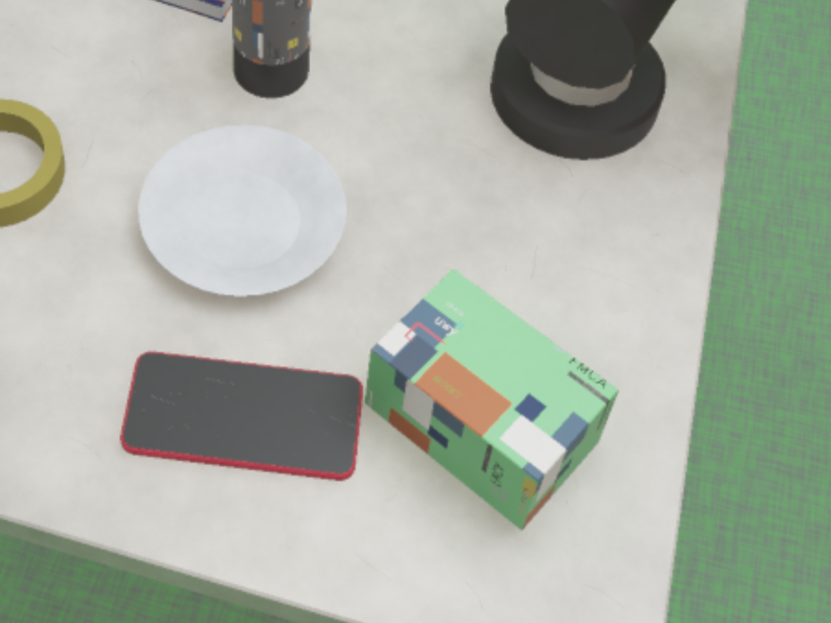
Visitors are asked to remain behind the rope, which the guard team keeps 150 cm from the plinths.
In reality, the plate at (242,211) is 14.8 cm wide.
